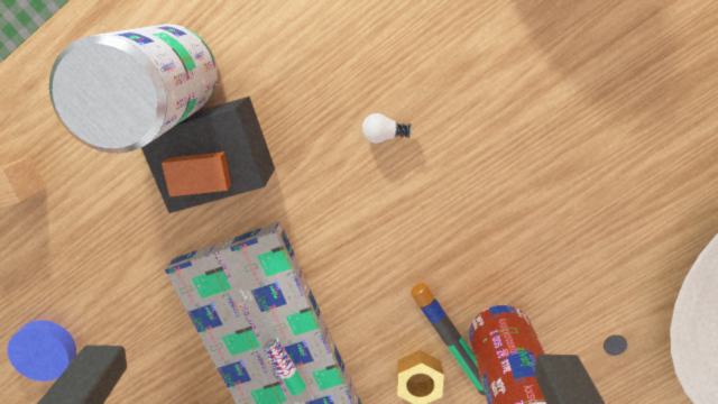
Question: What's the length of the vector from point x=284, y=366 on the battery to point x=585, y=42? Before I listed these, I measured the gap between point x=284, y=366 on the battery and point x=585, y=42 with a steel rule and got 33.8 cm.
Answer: The stated value is 33.8 cm.

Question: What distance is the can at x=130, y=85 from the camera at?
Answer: The camera is 32.1 cm from the can at x=130, y=85.

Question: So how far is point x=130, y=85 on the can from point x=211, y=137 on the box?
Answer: 8.9 cm

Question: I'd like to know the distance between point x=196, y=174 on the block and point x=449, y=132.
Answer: It comes to 18.8 cm.

